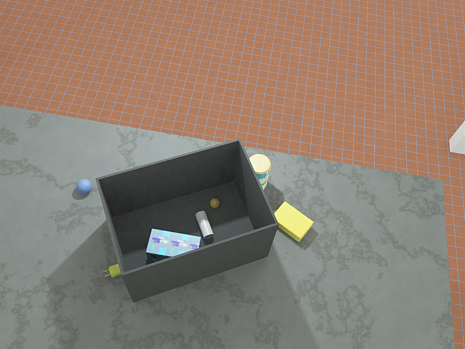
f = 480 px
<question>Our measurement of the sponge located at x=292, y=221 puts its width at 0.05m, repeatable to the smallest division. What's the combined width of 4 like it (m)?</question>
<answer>0.2m</answer>
